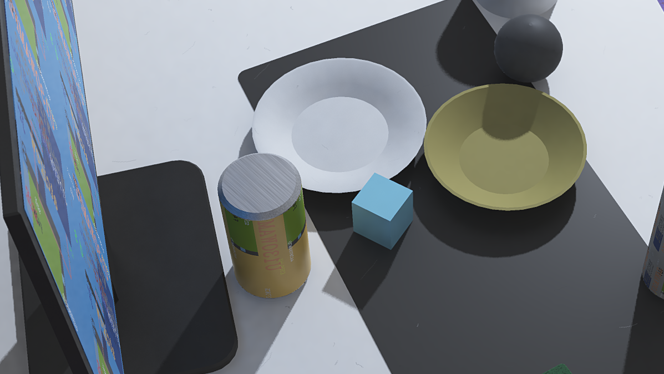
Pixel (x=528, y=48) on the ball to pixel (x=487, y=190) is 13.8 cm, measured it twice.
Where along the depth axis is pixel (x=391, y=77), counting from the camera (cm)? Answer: The depth is 118.7 cm.
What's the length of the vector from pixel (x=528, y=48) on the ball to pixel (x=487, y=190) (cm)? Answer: That's given as 13.8 cm.
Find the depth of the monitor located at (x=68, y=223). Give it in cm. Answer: The camera is 74.7 cm from the monitor located at (x=68, y=223).
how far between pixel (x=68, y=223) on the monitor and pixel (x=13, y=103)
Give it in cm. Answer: I get 13.4 cm.
